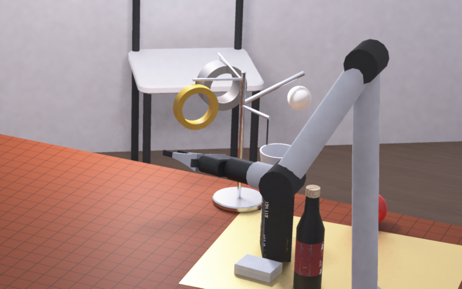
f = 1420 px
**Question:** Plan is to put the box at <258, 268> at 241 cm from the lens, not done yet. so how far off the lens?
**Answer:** ~306 cm

